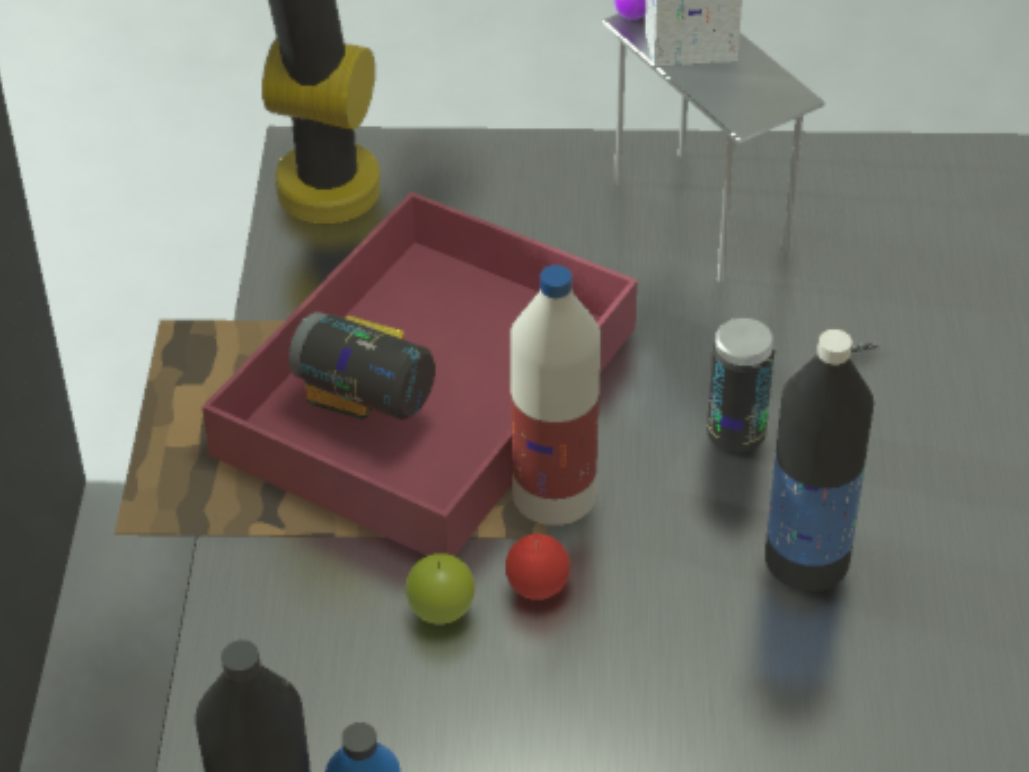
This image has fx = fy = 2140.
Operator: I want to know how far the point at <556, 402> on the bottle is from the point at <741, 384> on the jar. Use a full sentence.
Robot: Taking depth into account, the point at <556, 402> on the bottle and the point at <741, 384> on the jar are 23cm apart.
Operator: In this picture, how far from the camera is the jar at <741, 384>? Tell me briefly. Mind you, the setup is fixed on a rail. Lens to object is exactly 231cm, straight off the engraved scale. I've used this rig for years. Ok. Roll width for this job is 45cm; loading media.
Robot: The depth at the jar at <741, 384> is 231cm.
